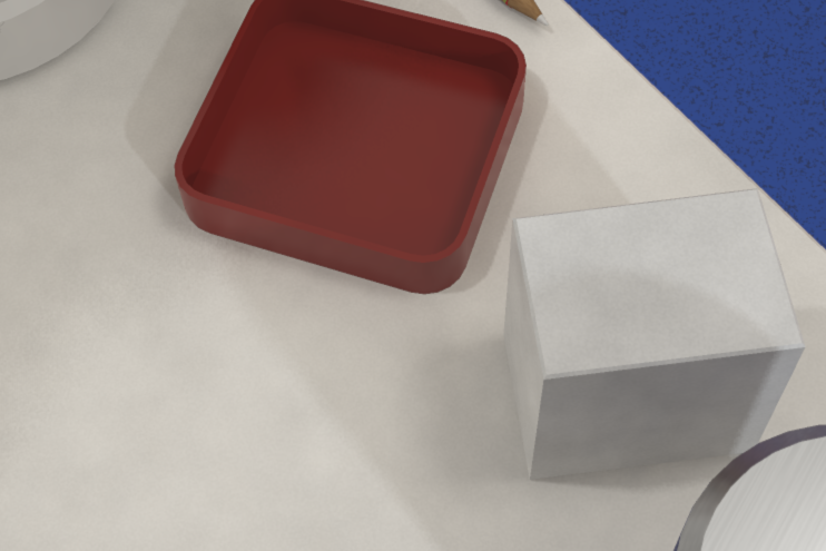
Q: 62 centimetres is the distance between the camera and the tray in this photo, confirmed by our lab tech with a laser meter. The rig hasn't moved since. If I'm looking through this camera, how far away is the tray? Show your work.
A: Distance from the camera = 62.0 cm, as given
So the depth is 62.0 cm.
